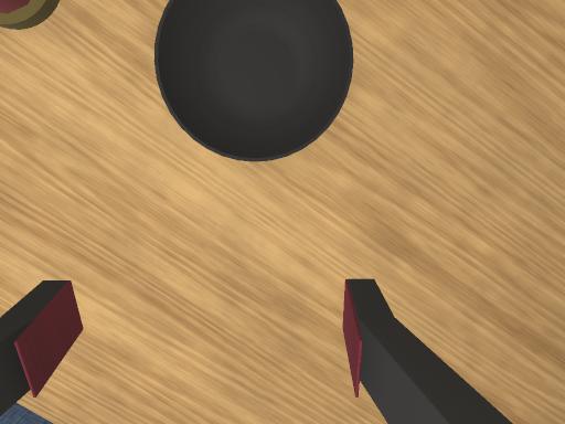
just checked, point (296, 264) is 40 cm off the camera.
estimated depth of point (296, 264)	40 cm
